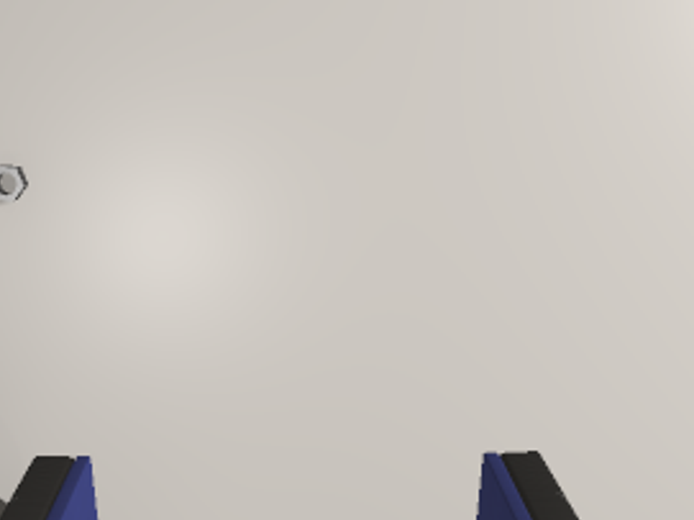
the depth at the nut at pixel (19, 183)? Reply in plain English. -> The camera depth at the nut at pixel (19, 183) is 30.1 centimetres.
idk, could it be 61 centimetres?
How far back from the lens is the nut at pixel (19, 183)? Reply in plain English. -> The camera sees the nut at pixel (19, 183) at a depth of 30.1 centimetres.
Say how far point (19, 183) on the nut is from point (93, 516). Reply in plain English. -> The 3D distance between point (19, 183) on the nut and point (93, 516) comes to 20.6 centimetres.
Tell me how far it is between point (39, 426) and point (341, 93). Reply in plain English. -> Going straight from point (39, 426) to point (341, 93) covers 18.1 centimetres.
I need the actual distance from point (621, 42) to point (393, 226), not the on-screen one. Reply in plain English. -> As the crow flies, point (621, 42) to point (393, 226) is 11.8 centimetres.
